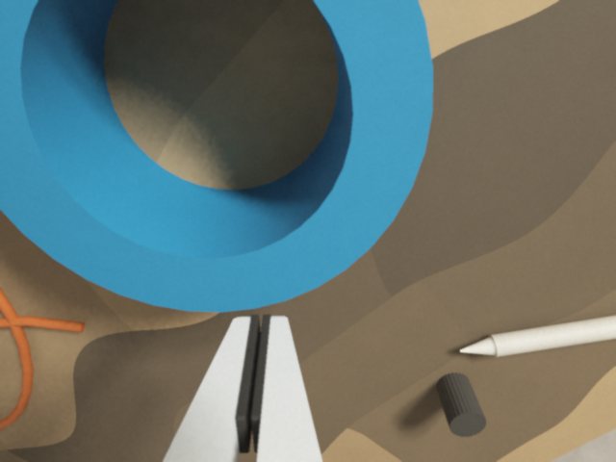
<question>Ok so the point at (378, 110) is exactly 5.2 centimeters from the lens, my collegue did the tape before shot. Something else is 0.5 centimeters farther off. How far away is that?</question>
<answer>5.7 centimeters</answer>
